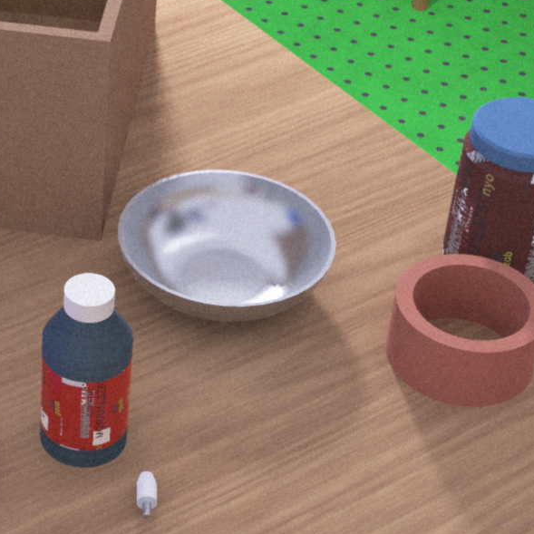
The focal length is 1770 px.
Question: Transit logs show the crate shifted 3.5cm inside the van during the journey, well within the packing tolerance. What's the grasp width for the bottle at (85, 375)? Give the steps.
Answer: Distance from the camera ≈ 106.6 cm
Edge pixels: (42, 369), (131, 371)
Size in pixels = √((131 - 42)² + (371 - 369)²) = 89 px
Actual size = distance from the camera × size in pixels / focal length = 106.6 × 89 / 1770 = 5.4 cm
